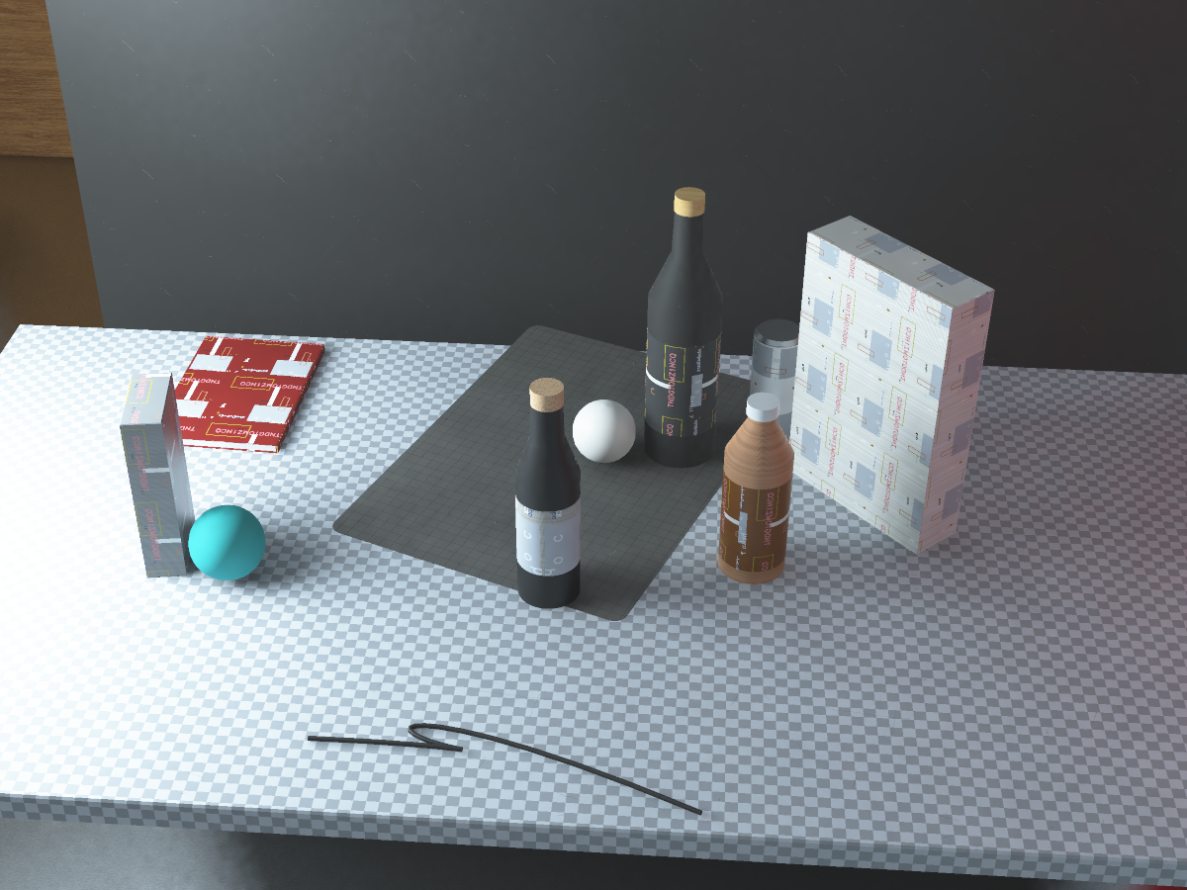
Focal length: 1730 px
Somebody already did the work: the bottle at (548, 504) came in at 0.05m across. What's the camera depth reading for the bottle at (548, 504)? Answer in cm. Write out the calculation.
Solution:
Actual size = 5.0 cm (given)
Edges: (515, 493), (580, 493)
Size in the image = 580 - 515 = 65 px
Depth = focal length · actual size / size in the image = 1730 · 5.0 / 65 = 133.1 cm
